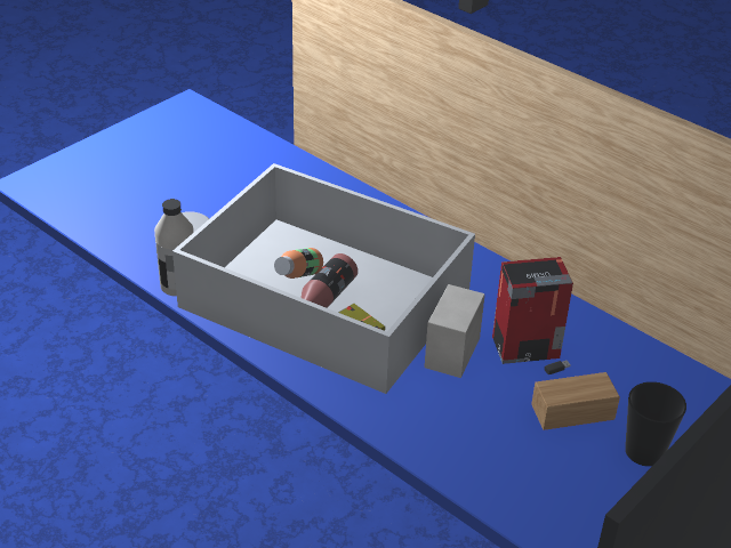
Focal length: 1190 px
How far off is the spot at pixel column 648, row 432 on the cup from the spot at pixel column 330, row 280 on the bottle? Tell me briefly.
About 0.58 meters, straight-line.

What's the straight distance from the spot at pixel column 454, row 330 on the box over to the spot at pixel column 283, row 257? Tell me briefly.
Just about 0.3 meters.

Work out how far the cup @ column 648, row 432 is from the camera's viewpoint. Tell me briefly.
1.69 meters or so.

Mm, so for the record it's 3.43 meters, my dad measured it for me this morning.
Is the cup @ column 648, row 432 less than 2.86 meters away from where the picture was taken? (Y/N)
N

